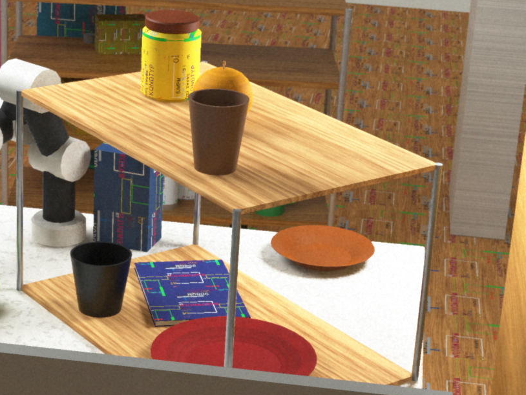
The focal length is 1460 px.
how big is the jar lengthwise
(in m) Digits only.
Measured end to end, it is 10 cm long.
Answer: 0.1
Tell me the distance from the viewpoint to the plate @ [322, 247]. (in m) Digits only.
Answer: 1.86
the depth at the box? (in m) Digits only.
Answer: 1.8
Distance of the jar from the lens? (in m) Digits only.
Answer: 1.57
